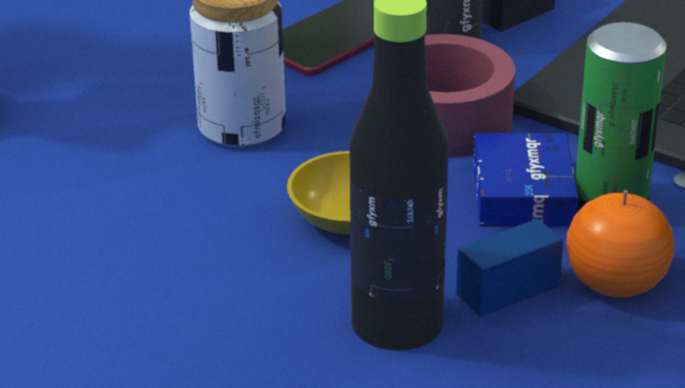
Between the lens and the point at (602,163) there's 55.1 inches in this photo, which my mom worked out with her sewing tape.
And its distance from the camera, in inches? 55.1 inches.
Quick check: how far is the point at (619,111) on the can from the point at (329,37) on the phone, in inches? 17.1 inches.
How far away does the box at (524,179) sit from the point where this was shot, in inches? 56.3 inches.
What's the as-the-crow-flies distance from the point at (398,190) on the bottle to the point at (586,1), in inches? 26.4 inches.
